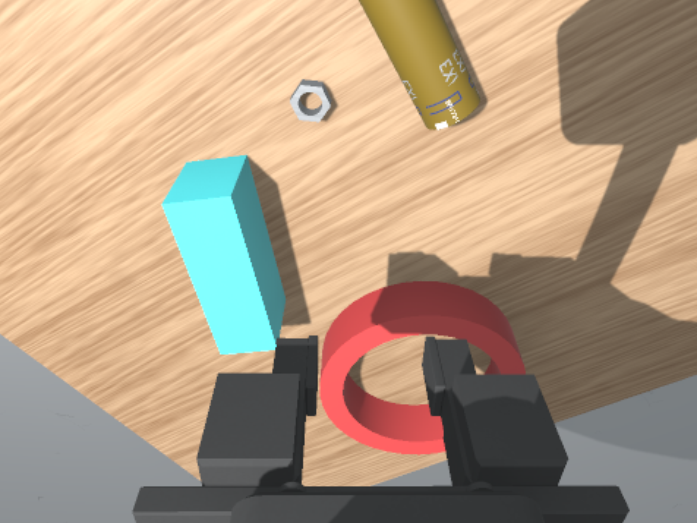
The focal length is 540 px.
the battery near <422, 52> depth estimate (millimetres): 171
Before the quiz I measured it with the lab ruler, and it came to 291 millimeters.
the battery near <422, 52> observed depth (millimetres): 291
